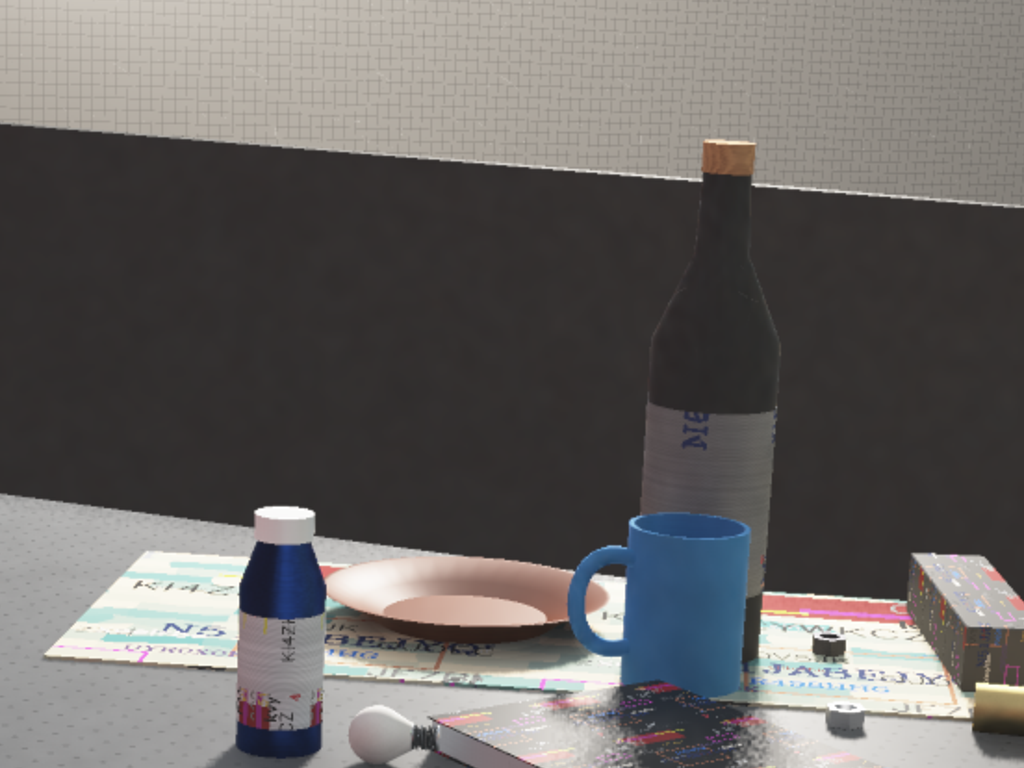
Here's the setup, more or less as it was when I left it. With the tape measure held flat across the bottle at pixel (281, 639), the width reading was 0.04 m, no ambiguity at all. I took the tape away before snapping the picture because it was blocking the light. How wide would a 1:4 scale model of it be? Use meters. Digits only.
0.01

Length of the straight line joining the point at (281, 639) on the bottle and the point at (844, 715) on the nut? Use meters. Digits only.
0.3

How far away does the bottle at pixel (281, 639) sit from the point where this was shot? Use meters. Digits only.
1.24

